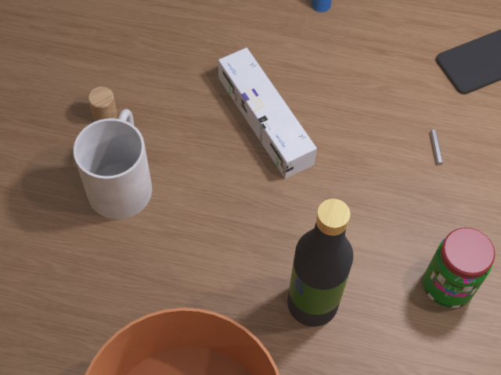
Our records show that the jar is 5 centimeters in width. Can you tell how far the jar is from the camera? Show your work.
Actual size ≈ 5.0 cm (from the question)
Endpoints: (434, 254), (483, 281)
Size in the image = √((483 − 434)² + (281 − 254)²) = 56 px
Focal length ≈ 830 px
Depth = focal length × actual size ÷ size in the image = 830 × 5.0 ÷ 56 = 74.1 cm
